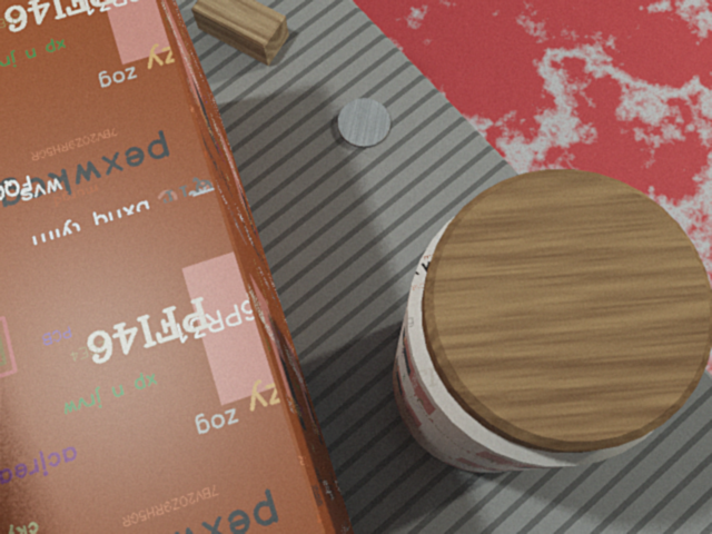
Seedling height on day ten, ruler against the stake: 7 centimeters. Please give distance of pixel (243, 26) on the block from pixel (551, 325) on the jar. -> Around 22 centimeters
